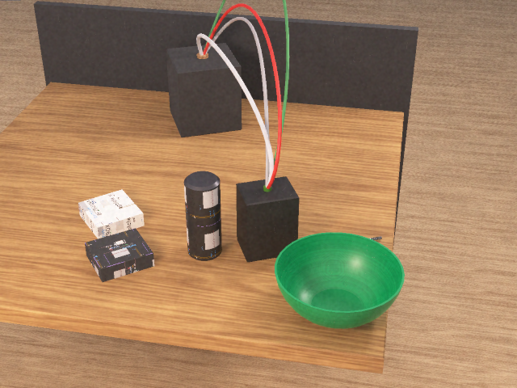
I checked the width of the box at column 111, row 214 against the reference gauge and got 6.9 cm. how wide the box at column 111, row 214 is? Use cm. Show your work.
Physical size ≈ 6.9 cm, as given
No estimate is needed, so the answer is 6.9 cm.
